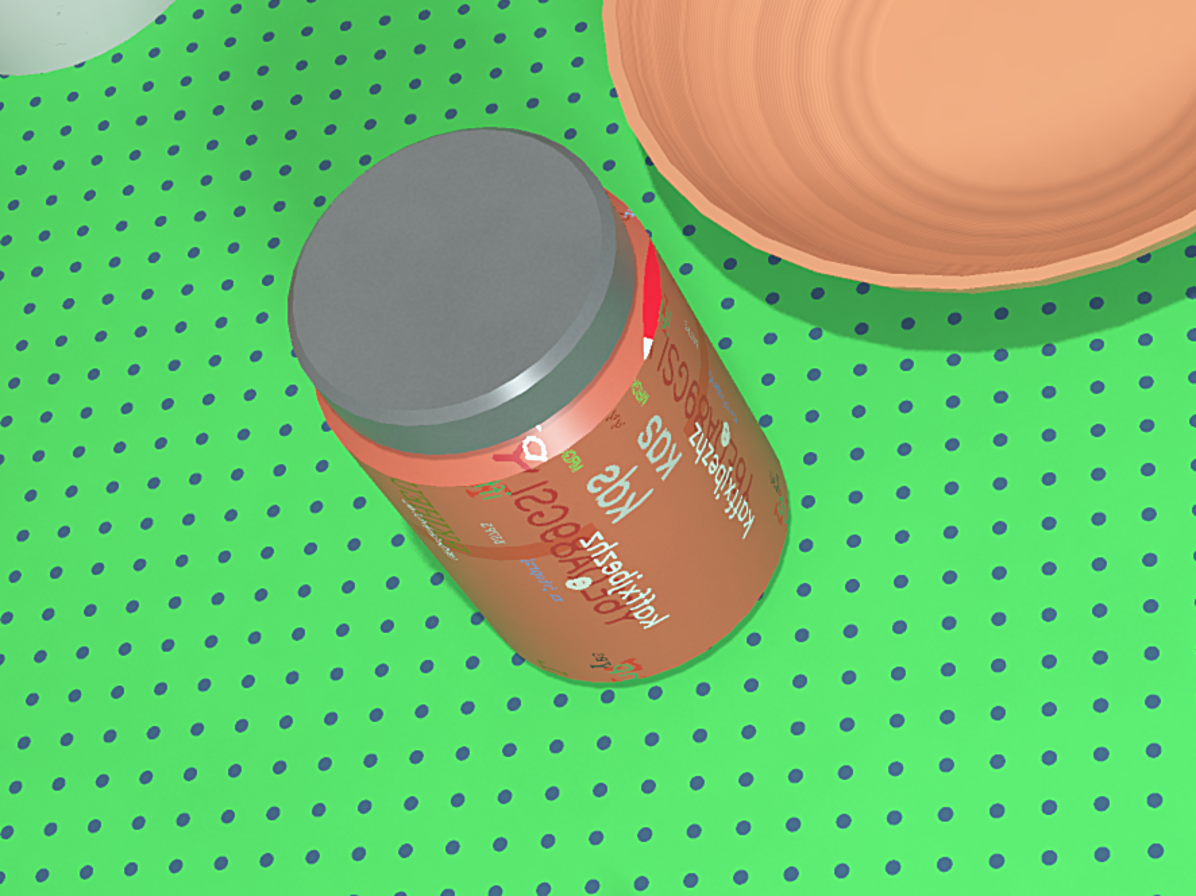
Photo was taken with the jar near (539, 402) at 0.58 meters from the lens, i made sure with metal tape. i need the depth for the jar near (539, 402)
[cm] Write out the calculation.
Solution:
Distance from the camera ≈ 58.0 cm, as given
No estimate is needed, so the answer is 58.0 cm.
